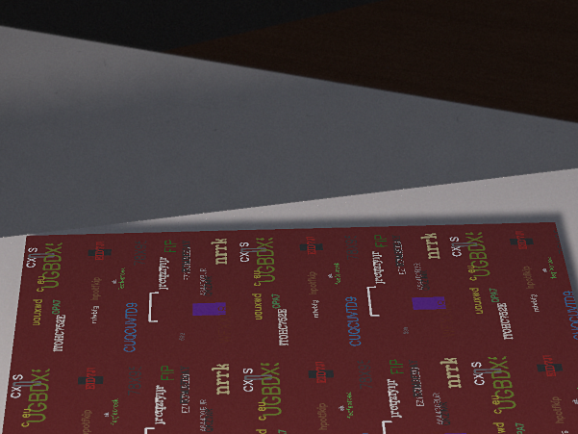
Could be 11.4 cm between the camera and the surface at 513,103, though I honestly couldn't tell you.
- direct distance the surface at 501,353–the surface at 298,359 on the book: 6.4 cm
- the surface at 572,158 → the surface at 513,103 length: 137.7 cm
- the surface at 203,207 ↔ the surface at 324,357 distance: 63.9 cm
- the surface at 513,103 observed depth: 272.7 cm
